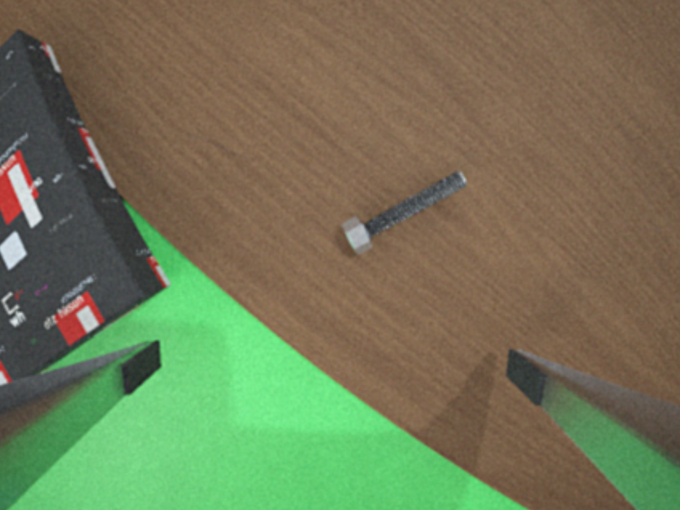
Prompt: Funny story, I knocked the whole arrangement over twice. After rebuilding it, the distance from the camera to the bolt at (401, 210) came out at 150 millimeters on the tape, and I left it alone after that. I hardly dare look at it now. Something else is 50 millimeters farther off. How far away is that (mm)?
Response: 200 millimeters

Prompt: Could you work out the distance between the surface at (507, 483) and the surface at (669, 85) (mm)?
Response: Roughly 199 millimeters

